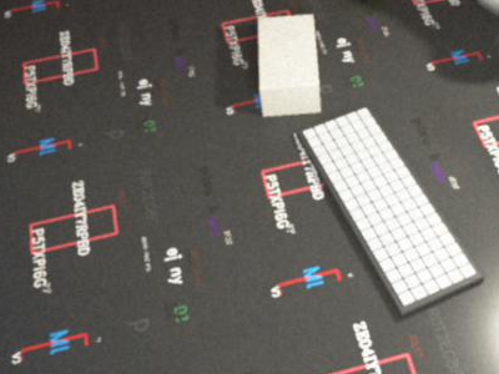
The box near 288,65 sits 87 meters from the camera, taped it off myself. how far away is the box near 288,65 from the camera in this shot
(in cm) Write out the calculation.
87 meters can't be right, so I'll go by the picture.
Real size: about 9.0 cm
Edges: (259, 67), (315, 63)
Apparent size = sqrt((315 - 259)^2 + (67 - 63)^2) = 56 px
Focal length: about 870 px
Distance from the camera = focal length * real size / apparent size = 870 * 9.0 / 56 = 139.8 cm
